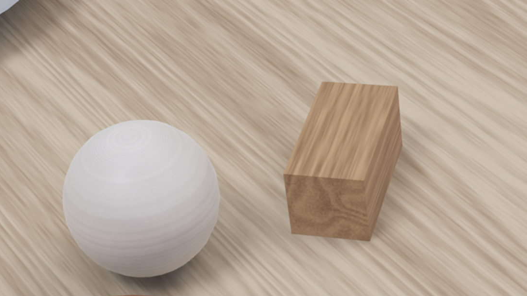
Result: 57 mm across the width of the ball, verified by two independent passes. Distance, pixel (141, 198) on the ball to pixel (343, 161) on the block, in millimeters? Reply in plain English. I get 81 mm.
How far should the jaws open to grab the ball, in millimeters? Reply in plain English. 57 mm wide.
